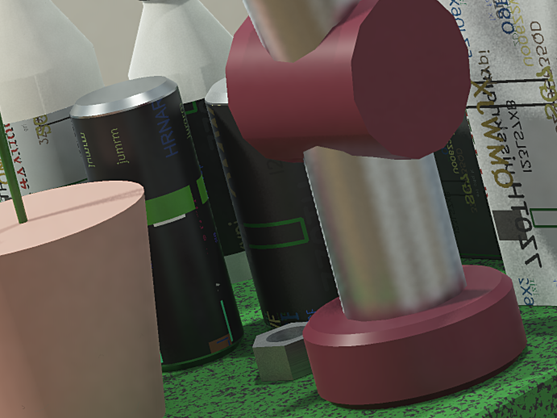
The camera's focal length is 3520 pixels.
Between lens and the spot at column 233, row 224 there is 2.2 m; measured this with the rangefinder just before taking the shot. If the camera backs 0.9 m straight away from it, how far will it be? 3.1 m
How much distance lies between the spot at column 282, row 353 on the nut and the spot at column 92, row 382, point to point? 0.1 m
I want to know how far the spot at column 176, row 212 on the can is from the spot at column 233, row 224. 0.2 m
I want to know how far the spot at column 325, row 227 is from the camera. 1.9 m
